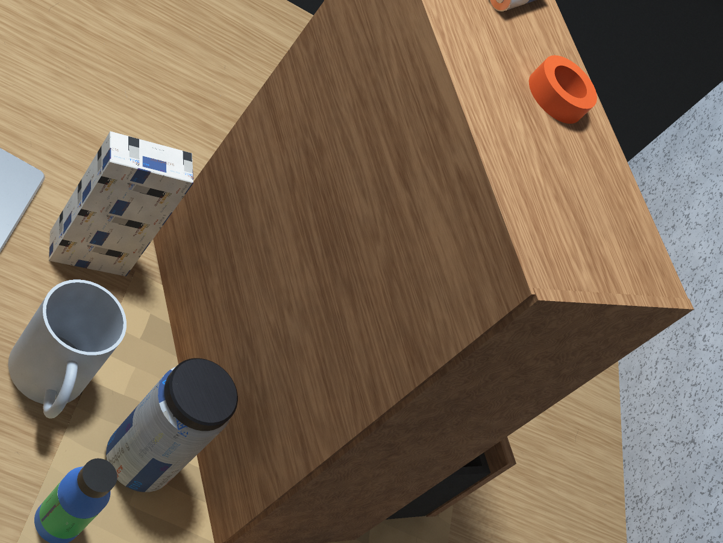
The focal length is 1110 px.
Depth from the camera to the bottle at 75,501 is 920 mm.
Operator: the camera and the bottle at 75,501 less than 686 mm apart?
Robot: no
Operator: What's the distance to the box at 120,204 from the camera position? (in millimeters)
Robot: 1065 mm
